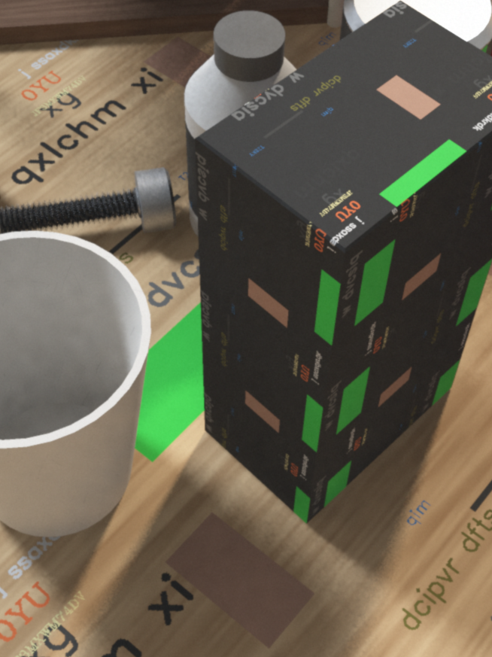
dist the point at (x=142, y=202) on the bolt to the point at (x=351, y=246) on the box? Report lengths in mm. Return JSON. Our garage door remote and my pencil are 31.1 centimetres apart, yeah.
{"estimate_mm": 228}

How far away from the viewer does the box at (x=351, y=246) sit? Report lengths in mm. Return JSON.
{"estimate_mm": 302}

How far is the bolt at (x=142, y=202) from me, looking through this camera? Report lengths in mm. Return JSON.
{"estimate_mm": 513}

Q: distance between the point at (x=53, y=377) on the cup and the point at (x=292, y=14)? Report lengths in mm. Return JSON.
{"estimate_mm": 279}

